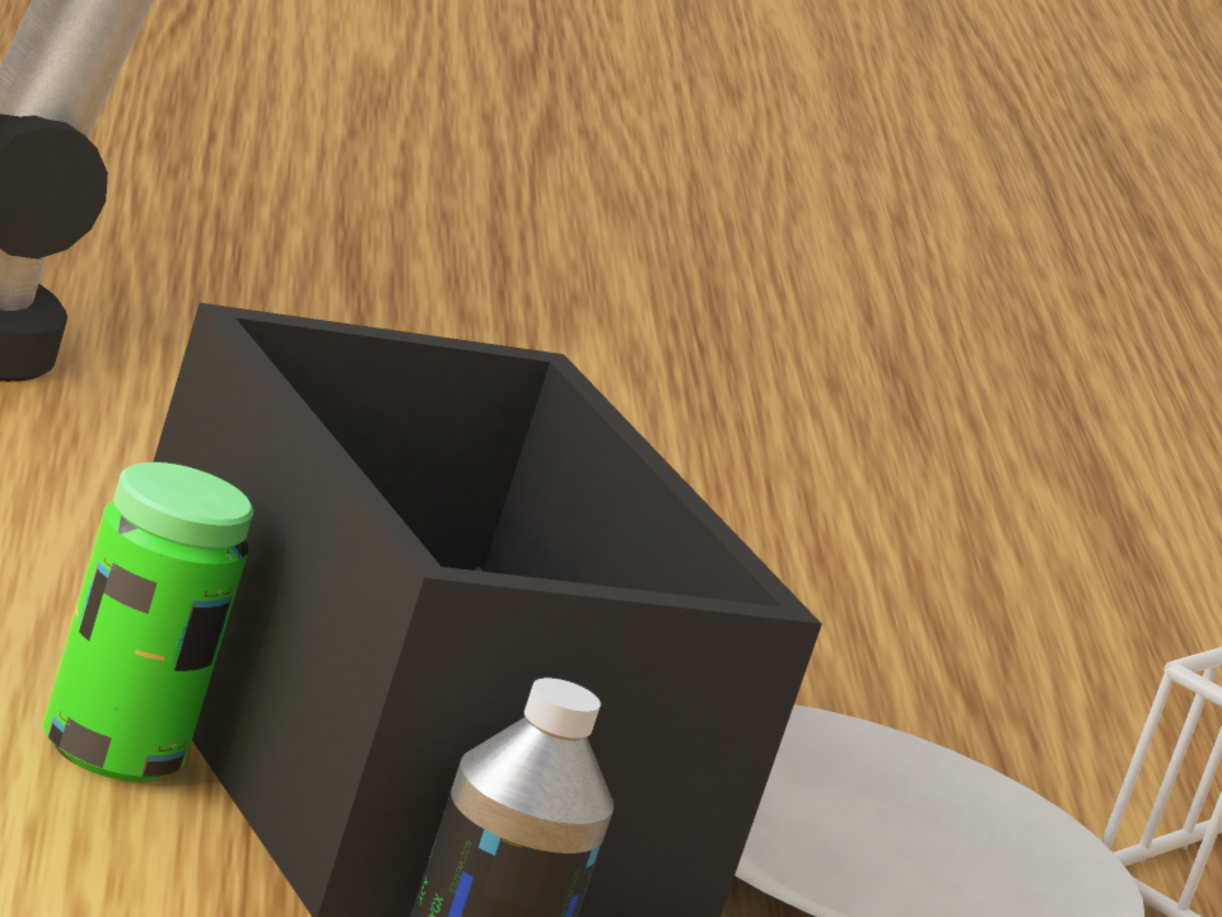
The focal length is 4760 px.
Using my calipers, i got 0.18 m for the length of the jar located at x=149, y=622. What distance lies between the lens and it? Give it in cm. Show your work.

Real size = 18.0 cm (given)
Endpoints: (104, 776), (194, 469)
Size in the image = sqrt((194 - 104)^2 + (776 - 469)^2) = 320 px
Distance = focal length * real size / size in the image = 4760 * 18.0 / 320 = 267.8 cm
